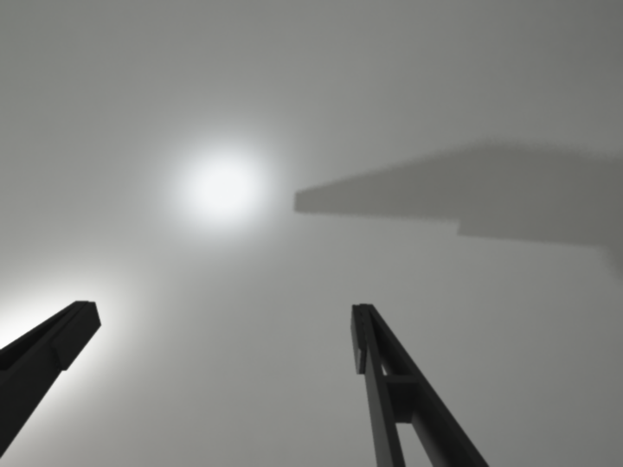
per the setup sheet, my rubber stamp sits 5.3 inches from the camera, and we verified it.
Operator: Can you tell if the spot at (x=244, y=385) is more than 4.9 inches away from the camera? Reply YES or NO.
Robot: YES
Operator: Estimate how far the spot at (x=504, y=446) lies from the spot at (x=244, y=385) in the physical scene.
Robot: 4.3 inches
